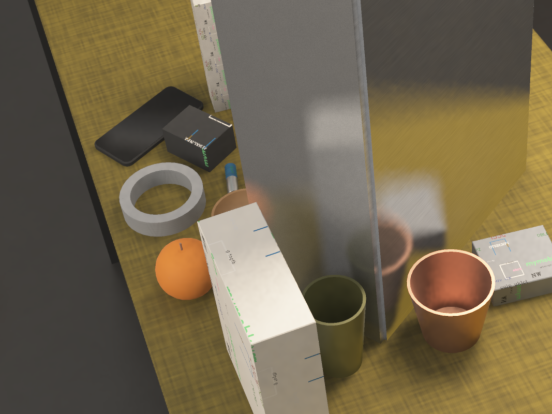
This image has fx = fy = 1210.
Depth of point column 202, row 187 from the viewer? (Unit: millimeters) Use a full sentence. The z-distance from the camera to point column 202, row 187 is 1458 mm.
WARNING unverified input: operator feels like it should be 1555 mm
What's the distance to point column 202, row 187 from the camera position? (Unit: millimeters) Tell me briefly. The scene depth at point column 202, row 187 is 1458 mm.
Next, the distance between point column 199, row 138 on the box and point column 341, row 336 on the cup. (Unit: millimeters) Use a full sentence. From point column 199, row 138 on the box to point column 341, row 336 on the cup it is 392 mm.
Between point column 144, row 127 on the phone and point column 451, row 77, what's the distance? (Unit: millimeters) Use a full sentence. Between point column 144, row 127 on the phone and point column 451, row 77, the distance is 523 mm.
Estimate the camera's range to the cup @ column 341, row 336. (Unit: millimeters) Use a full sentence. The z-distance from the camera to the cup @ column 341, row 336 is 1208 mm.
